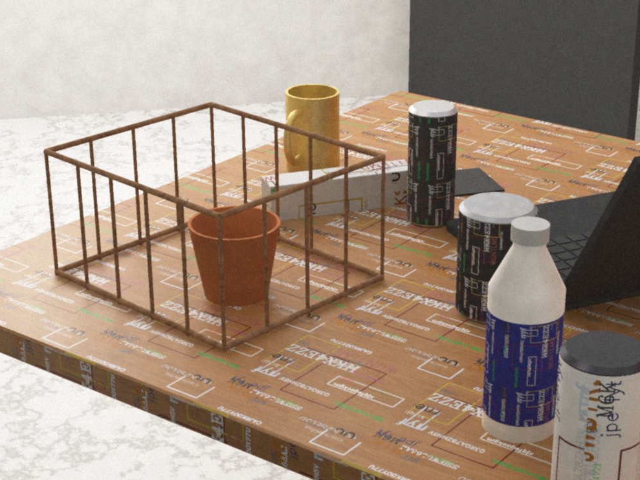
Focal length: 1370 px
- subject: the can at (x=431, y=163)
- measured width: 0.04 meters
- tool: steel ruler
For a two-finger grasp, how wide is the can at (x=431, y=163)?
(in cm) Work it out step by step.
Physical size = 4.0 cm (given)
No estimate is needed, so the answer is 4.0 cm.
